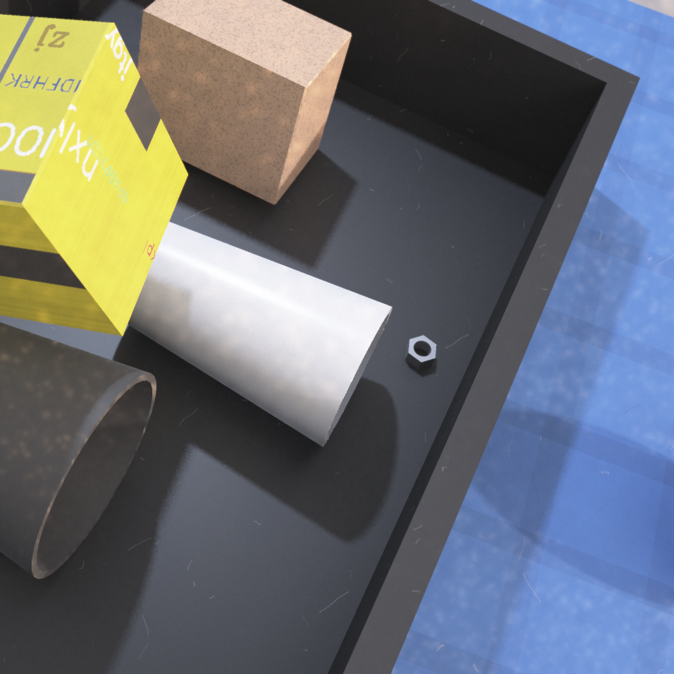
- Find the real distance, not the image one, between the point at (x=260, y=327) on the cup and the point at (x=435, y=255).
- approximately 139 mm
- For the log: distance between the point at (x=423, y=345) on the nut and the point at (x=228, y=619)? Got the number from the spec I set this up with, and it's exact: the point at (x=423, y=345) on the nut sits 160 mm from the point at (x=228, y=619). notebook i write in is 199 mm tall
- 160 mm
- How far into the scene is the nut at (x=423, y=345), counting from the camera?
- approximately 471 mm
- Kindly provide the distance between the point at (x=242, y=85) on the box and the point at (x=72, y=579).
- approximately 230 mm
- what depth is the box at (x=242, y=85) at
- approximately 450 mm
